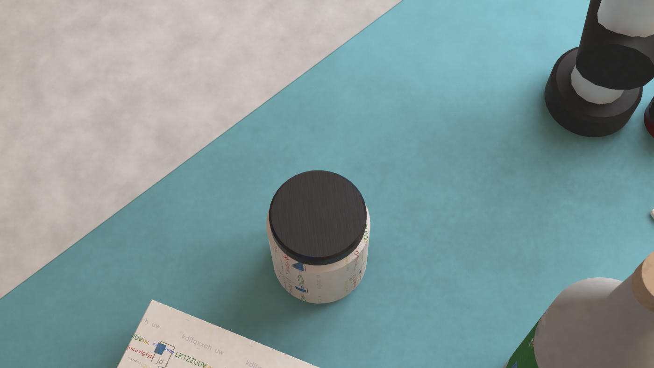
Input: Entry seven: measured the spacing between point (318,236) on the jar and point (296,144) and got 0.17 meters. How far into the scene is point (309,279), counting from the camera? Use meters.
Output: 0.677 m.
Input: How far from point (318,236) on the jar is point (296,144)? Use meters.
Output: 0.17 m.
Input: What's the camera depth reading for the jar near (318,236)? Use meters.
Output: 0.652 m.
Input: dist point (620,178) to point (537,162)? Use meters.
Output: 0.075 m.
